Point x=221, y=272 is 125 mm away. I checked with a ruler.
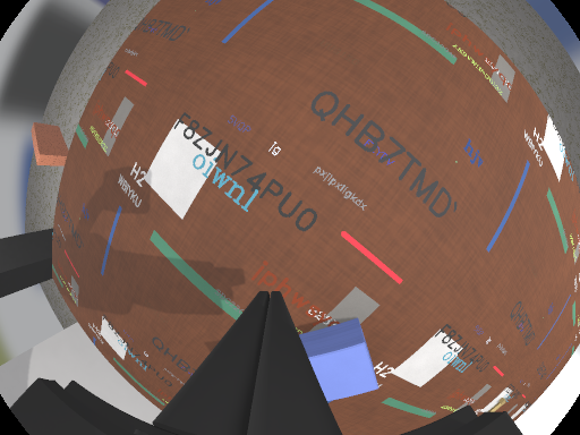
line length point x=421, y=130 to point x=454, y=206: 49 mm
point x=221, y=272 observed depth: 125 mm
